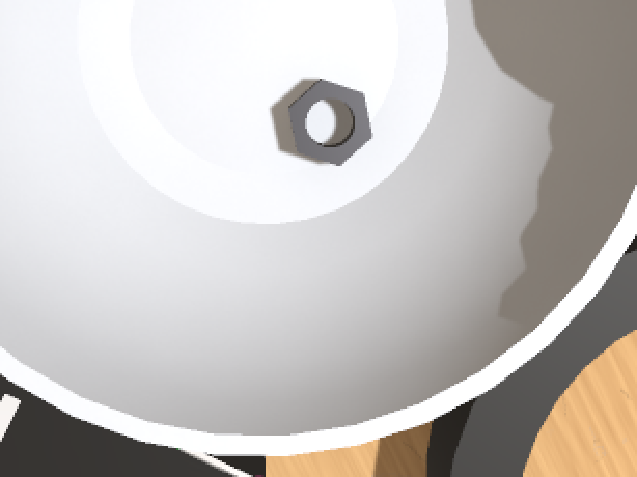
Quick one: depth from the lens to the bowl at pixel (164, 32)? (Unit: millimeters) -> about 193mm
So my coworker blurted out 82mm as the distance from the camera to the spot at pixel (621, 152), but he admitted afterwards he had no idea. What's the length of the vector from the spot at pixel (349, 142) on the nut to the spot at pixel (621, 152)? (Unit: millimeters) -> about 47mm
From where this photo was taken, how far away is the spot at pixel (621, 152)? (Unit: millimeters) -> about 164mm
